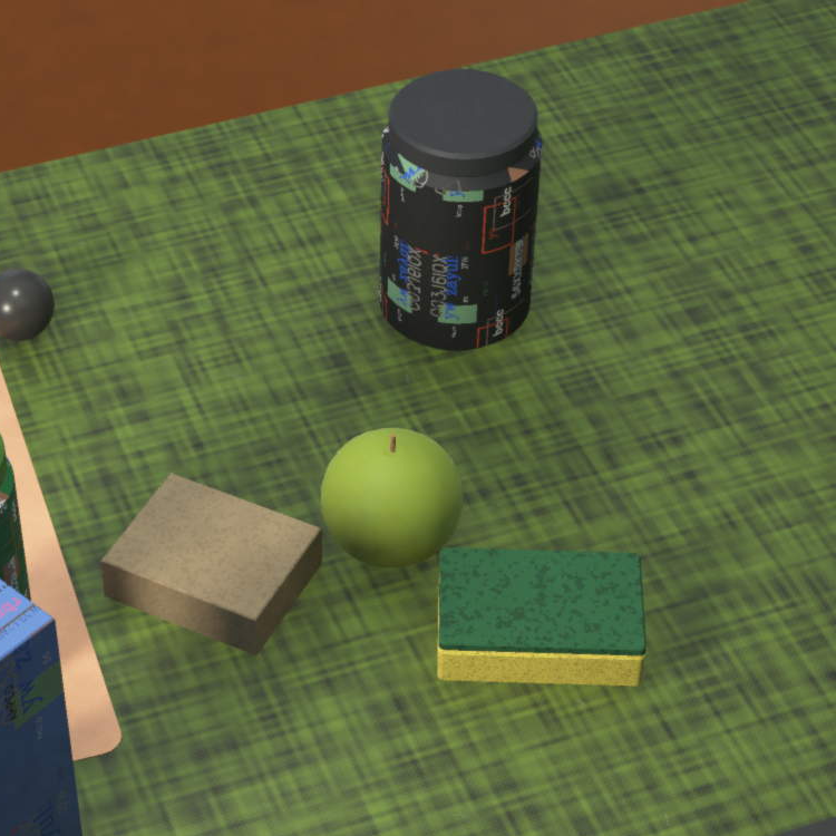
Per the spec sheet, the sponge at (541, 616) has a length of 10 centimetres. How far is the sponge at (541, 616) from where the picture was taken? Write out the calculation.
Actual span ≈ 10.0 cm, as given
Edge pixels: (438, 614), (643, 619)
Span in pixels = √((643 - 438)² + (619 - 614)²) = 205 px
Focal length ≈ 2430 px
Depth = focal length × actual span / span in pixels = 2430 × 10.0 / 205 = 118.5 cm
